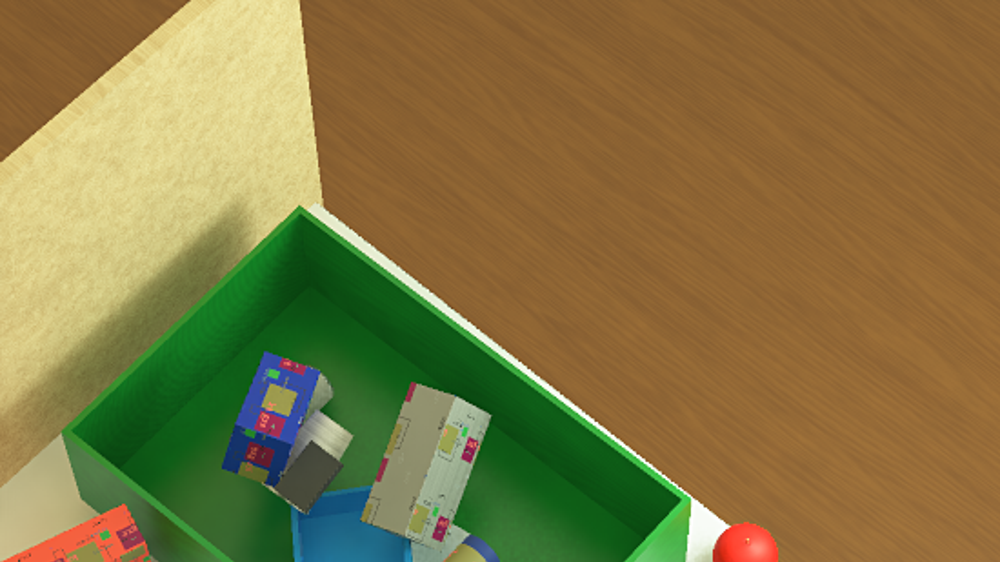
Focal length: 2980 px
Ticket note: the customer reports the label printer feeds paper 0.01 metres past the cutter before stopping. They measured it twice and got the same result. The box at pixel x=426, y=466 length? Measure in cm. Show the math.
Depth ≈ 336.7 cm
Opposite edges: (400, 537), (452, 395)
Size in the image = √((452 − 400)² + (537 − 395)²) = 151 px
Physical size = depth × size in the image ÷ focal length = 336.7 × 151 ÷ 2980 = 17.1 cm
